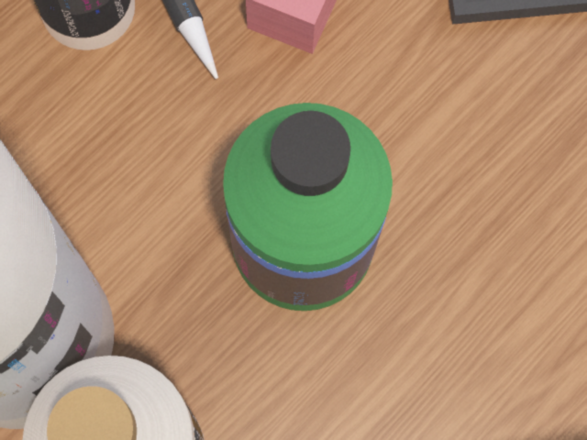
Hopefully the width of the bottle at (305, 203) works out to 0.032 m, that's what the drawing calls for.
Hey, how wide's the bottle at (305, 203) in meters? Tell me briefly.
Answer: Somewhere near 0.067 m.
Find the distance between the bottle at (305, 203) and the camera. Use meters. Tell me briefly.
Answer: Roughly 0.464 m.
